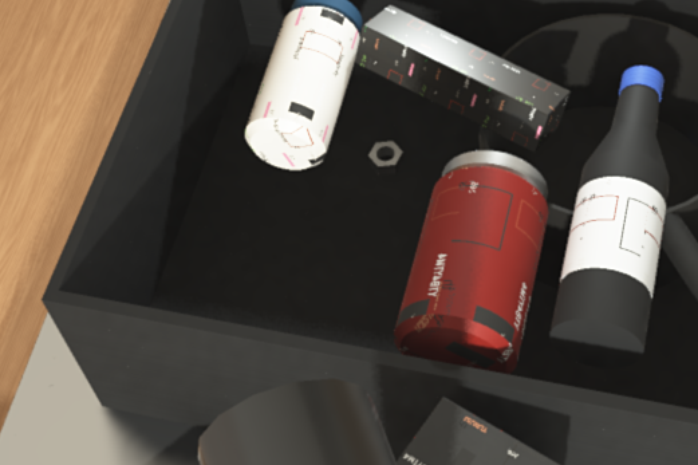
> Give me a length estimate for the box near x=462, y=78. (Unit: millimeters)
166 millimetres
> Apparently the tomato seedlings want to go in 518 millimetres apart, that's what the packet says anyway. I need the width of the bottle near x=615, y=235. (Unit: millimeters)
58 millimetres
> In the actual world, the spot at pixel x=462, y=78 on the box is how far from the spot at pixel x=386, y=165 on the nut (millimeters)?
162 millimetres
